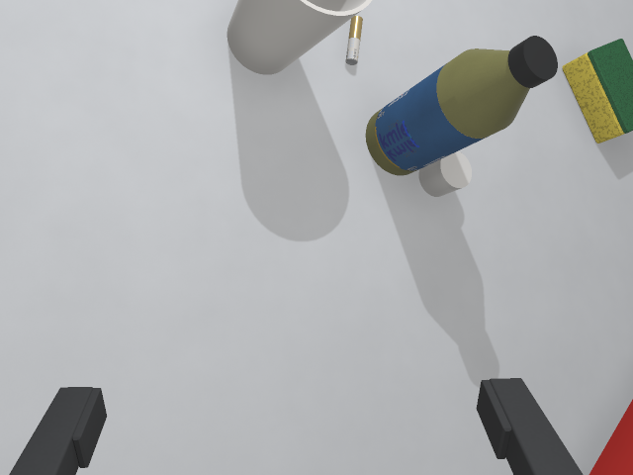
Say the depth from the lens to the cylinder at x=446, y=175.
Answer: 49.6 centimeters
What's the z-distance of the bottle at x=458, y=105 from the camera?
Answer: 40.4 centimeters
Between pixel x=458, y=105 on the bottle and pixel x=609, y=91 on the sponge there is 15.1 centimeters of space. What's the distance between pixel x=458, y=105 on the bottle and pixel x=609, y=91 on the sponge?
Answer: 15.1 centimeters
